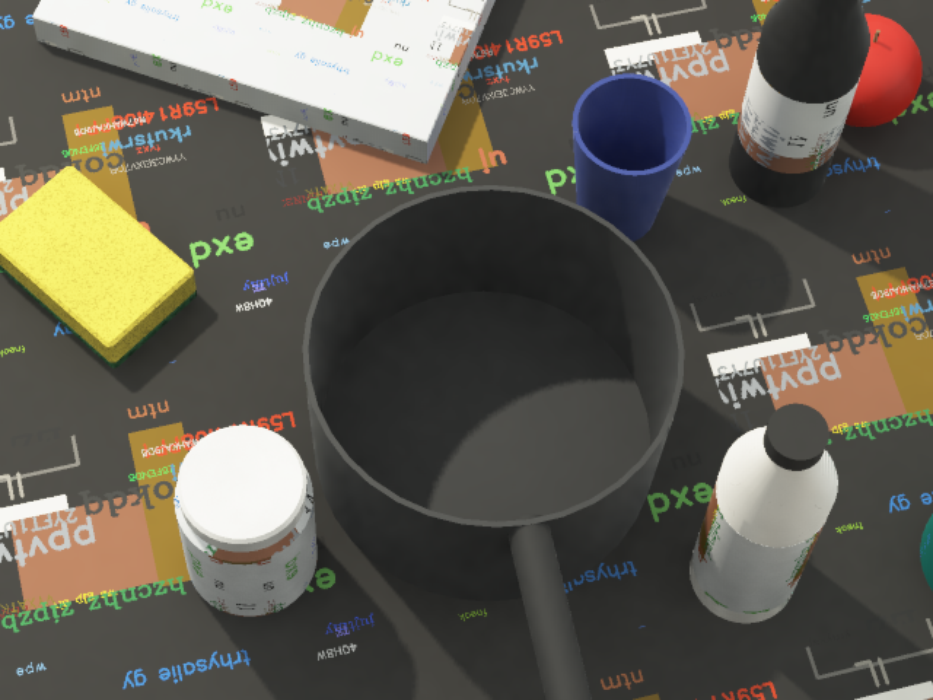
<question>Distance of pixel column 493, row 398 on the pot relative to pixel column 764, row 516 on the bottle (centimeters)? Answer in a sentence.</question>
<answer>The vector from pixel column 764, row 516 on the bottle to pixel column 493, row 398 on the pot has a length of 22.5 centimetres.</answer>
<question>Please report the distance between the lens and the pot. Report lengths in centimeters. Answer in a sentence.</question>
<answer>Seen from the camera, the pot lies at a depth of 129.5 centimetres.</answer>
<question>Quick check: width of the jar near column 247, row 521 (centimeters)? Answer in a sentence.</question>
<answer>In reality, the jar near column 247, row 521 is 7 centimetres wide.</answer>
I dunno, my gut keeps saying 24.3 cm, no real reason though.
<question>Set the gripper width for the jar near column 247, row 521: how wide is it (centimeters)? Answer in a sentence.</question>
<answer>Measured across, the jar near column 247, row 521 comes to 7 centimetres.</answer>
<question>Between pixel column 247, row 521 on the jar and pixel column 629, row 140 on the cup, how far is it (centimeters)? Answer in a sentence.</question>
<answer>The vector from pixel column 629, row 140 on the cup to pixel column 247, row 521 on the jar has a length of 35 centimetres.</answer>
